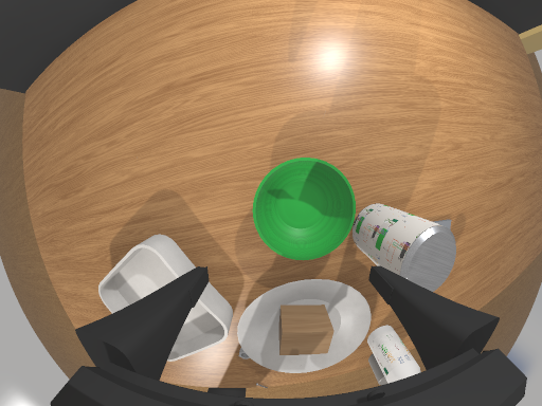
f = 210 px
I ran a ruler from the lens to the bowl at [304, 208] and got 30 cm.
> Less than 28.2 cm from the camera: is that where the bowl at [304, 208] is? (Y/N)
N
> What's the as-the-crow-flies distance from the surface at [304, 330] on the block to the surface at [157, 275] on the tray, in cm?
Roughly 26.3 cm
